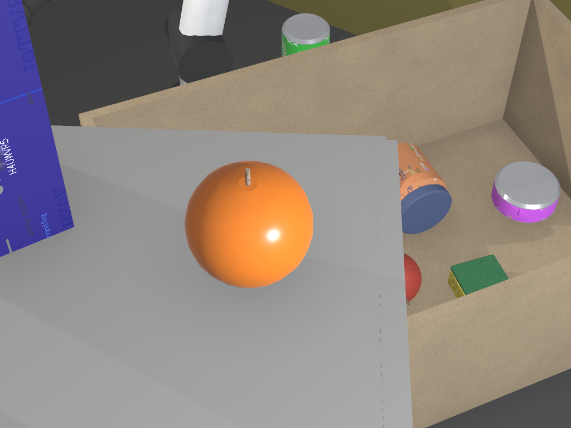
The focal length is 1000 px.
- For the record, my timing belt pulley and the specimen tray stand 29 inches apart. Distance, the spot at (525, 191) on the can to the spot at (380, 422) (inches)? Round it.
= 34
